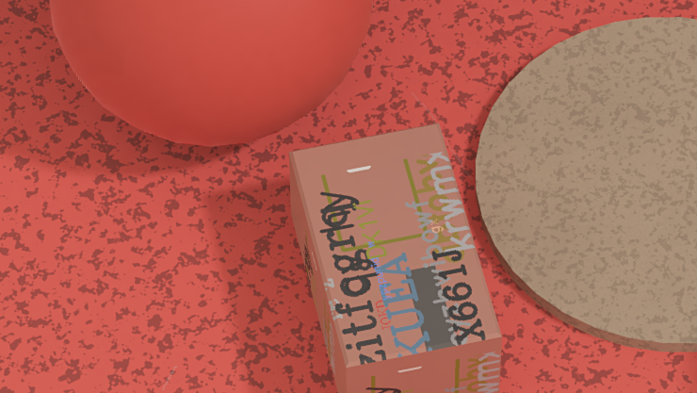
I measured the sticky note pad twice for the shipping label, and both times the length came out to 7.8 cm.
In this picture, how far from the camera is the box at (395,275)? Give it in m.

0.854

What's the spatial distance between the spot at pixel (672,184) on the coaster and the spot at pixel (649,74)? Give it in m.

0.032

